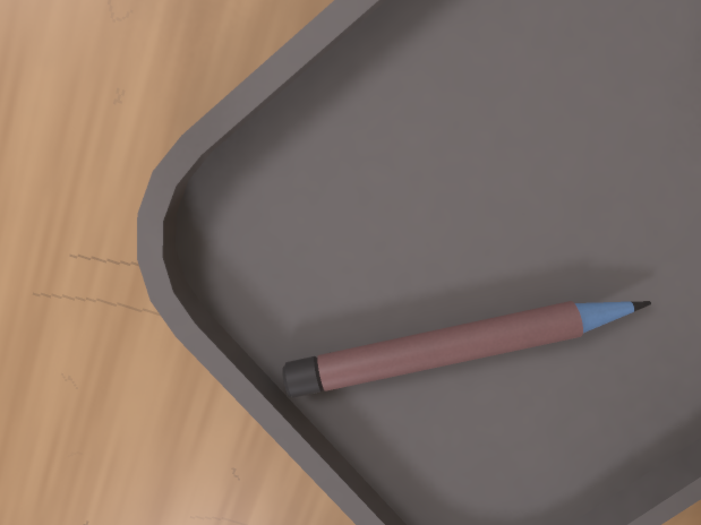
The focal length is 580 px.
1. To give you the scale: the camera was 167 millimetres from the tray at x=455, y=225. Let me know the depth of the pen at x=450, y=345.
165 millimetres
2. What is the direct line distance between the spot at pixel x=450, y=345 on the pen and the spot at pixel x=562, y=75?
80 millimetres
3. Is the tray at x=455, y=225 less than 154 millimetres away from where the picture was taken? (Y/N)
N
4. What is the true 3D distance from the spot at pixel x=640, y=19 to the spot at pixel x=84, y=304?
176 millimetres
